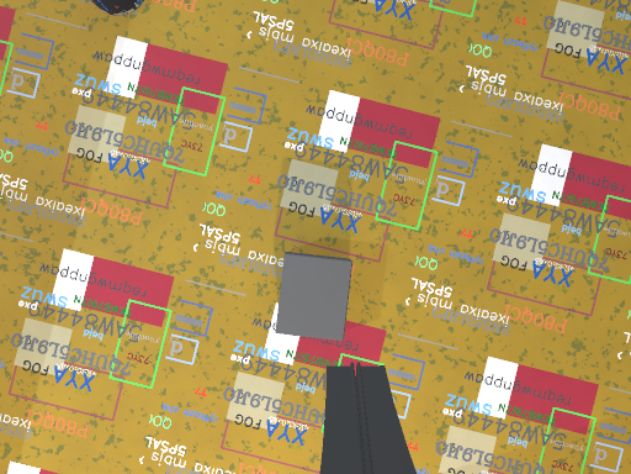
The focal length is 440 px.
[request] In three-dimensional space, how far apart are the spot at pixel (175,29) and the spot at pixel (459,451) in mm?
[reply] 464 mm.
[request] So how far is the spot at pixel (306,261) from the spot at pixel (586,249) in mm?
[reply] 258 mm.
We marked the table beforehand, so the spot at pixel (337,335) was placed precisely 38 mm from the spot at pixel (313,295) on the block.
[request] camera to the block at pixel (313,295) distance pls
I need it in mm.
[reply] 367 mm.
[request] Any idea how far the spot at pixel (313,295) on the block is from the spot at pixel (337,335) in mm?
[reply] 38 mm.
